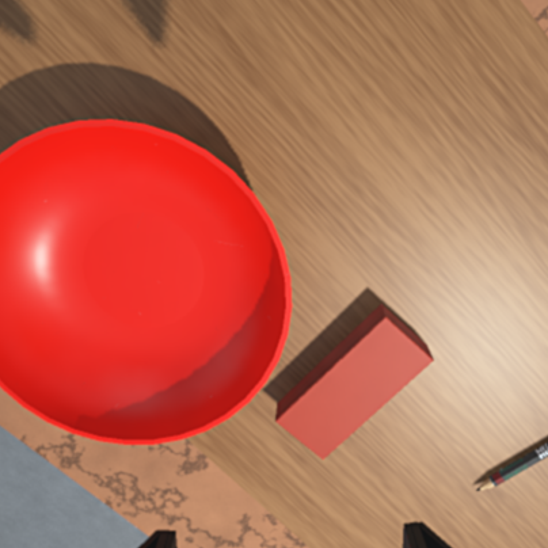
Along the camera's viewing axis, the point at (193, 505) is 15.5 in out.
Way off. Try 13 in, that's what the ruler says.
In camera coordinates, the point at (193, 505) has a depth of 13 in.
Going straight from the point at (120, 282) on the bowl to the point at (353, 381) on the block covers 4.9 in.
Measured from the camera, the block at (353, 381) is 11 in away.
